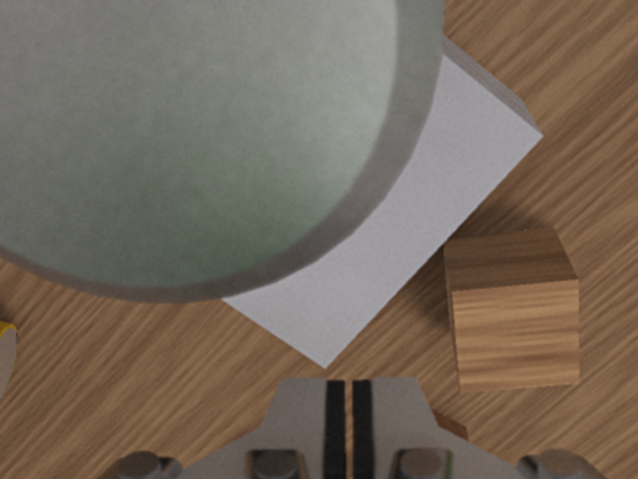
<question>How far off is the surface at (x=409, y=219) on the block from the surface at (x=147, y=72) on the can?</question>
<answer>About 124 mm, straight-line.</answer>
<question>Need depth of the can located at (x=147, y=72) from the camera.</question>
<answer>Approximately 68 mm.</answer>
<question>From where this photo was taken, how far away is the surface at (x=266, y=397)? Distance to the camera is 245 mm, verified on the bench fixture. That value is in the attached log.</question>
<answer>Depth: 245 mm.</answer>
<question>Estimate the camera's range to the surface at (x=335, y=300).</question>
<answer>It's 196 mm away.</answer>
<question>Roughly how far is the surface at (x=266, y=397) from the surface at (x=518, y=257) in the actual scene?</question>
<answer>Straight line: 88 mm.</answer>
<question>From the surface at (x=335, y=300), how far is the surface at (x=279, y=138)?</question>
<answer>It comes to 129 mm.</answer>
